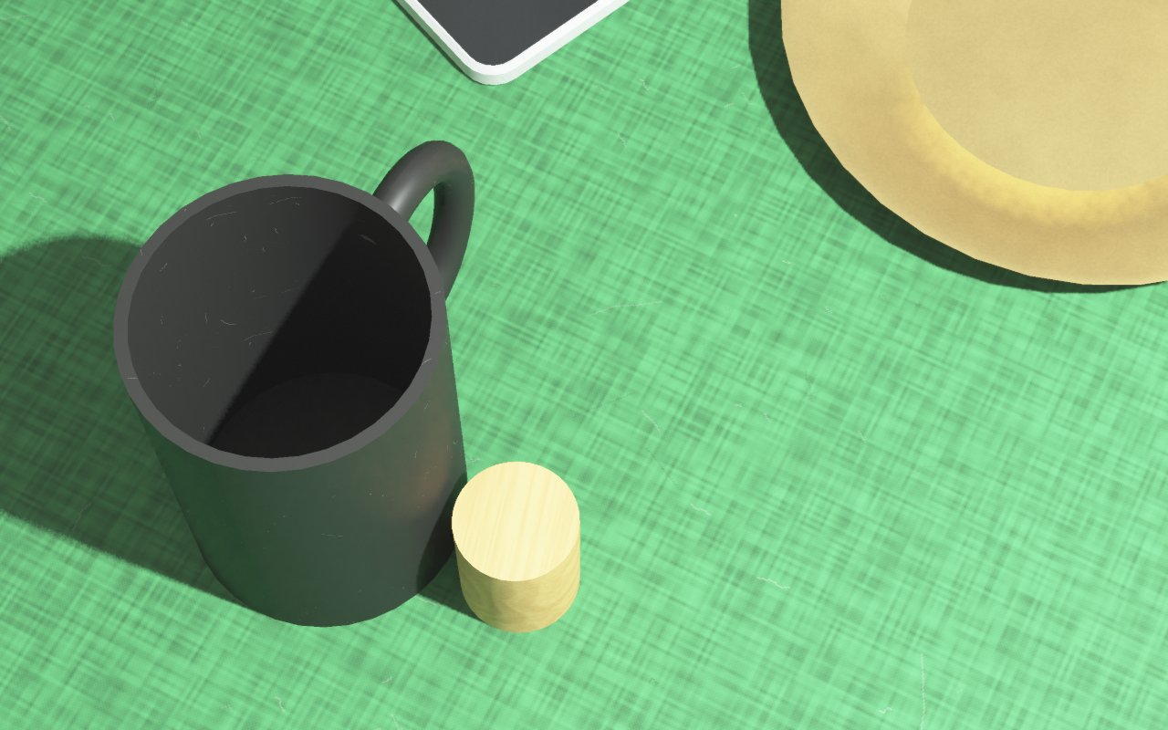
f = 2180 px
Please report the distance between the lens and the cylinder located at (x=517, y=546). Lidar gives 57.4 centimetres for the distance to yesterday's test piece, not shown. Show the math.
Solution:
Real span ≈ 2.9 cm
Endpoints: (455, 548), (579, 545)
Span in pixels = sqrt((579 - 455)^2 + (548 - 545)^2) = 124 px
Depth = focal length * real span / span in pixels = 2180 * 2.9 / 124 = 51.0 cm
